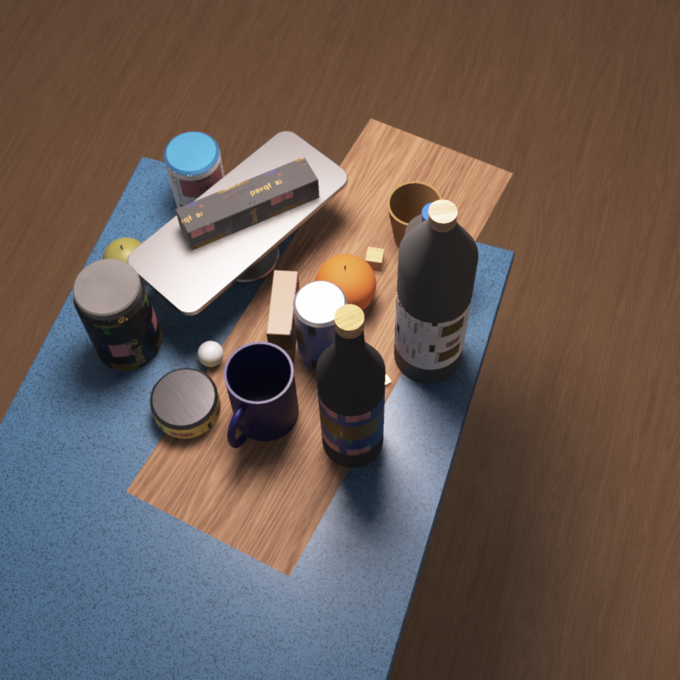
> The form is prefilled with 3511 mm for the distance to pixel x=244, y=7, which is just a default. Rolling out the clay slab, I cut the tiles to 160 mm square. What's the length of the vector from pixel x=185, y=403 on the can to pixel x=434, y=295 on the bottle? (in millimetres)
351
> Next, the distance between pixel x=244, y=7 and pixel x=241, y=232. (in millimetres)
1679
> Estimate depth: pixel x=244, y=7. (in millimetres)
2826
